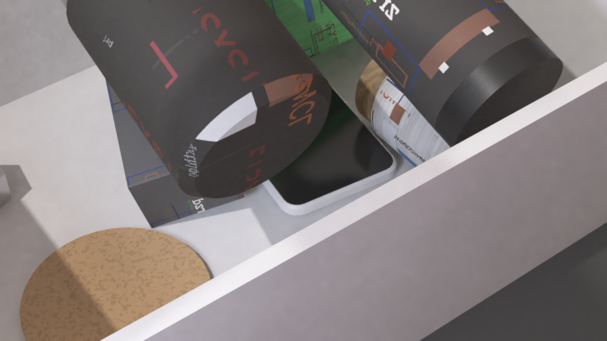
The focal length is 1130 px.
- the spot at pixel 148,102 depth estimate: 532 mm
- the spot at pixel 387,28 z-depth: 559 mm
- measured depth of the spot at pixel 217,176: 544 mm
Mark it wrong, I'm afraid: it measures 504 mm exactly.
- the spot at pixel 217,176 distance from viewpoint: 504 mm
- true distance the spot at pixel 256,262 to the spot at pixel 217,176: 88 mm
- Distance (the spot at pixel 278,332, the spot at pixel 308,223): 138 mm
